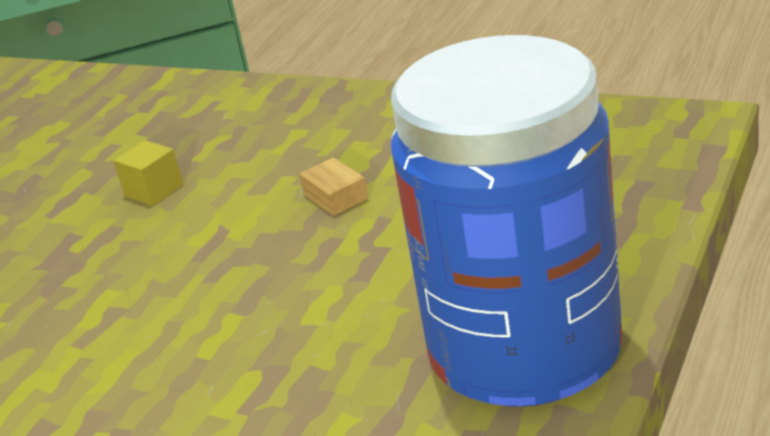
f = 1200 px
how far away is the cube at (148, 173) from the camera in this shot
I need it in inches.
23 in
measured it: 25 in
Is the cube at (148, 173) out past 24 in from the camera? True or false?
true
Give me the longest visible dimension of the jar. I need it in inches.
6 in
